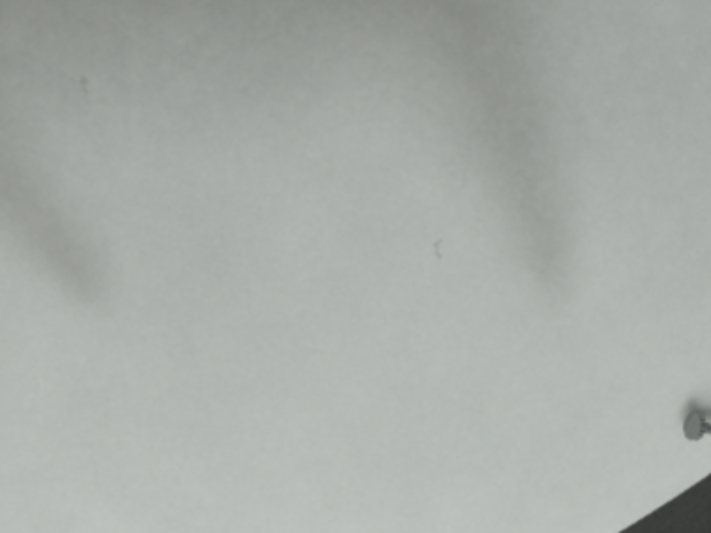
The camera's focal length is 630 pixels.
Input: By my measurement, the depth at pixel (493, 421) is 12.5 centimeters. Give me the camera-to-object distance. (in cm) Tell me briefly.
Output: Using the given value, 12.5 centimeters.
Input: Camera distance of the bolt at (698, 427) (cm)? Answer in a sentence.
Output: The depth is 12.4 centimeters.
